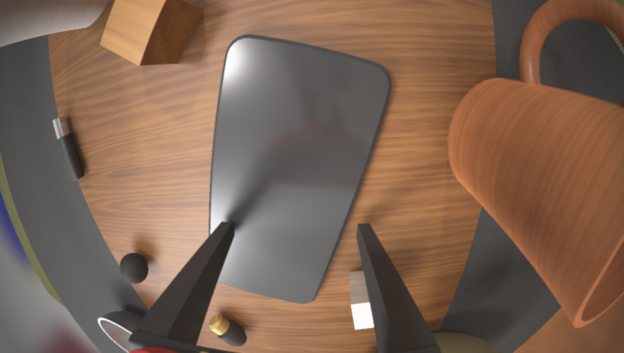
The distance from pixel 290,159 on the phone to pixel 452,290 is 158 millimetres.
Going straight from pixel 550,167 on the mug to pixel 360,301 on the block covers 116 millimetres.
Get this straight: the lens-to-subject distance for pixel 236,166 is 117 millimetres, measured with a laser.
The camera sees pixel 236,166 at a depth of 117 millimetres.
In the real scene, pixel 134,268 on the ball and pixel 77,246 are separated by 128 millimetres, point to point.
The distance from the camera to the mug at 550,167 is 46 millimetres.
